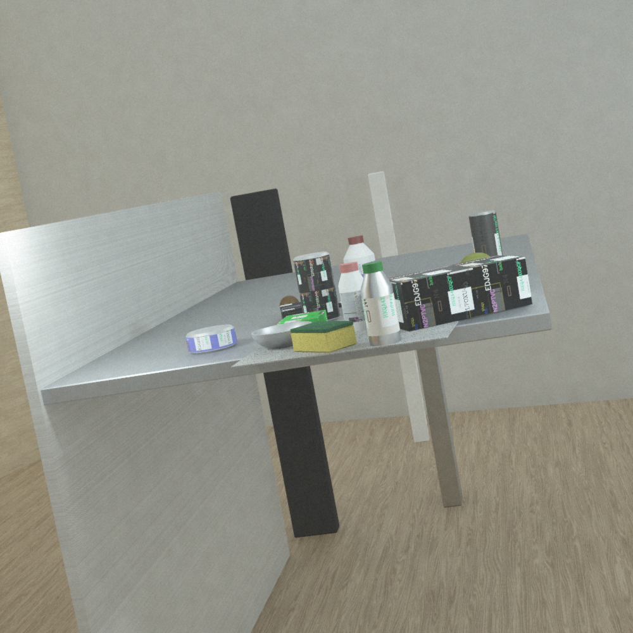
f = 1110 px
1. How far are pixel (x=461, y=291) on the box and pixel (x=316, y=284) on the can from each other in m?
0.33 m
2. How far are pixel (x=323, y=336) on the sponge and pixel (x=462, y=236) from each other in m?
2.96 m
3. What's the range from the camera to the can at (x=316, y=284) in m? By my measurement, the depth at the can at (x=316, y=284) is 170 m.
Roughly 1.96 m. The 170 m figure must have the wrong number or unit.
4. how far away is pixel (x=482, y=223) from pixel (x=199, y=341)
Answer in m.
0.61 m
